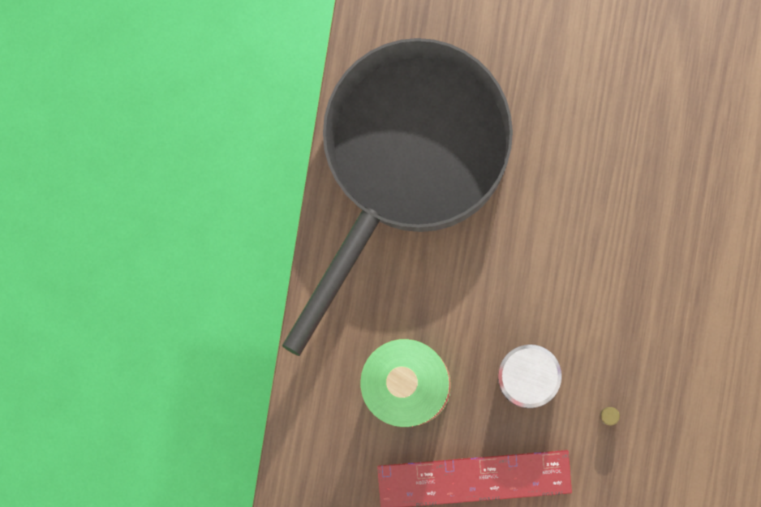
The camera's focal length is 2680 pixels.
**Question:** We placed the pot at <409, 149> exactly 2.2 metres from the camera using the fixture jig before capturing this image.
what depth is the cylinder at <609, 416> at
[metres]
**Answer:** 2.16

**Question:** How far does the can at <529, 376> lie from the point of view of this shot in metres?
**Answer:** 2.11

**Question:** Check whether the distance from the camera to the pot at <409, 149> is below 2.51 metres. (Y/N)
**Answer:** Y

